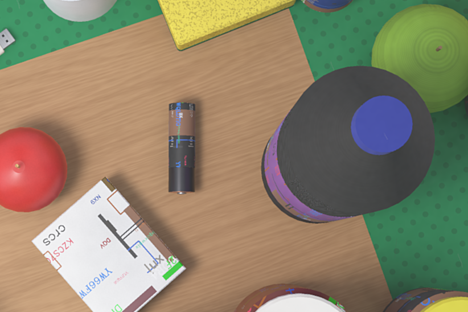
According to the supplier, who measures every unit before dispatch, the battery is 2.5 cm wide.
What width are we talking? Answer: 2.5 cm.
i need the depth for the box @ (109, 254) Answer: Approx. 107.6 cm.
